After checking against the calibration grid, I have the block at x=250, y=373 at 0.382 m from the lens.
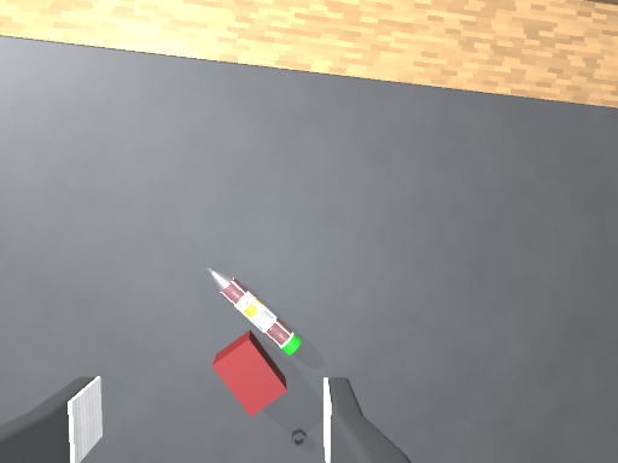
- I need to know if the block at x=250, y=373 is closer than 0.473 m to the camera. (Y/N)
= Y
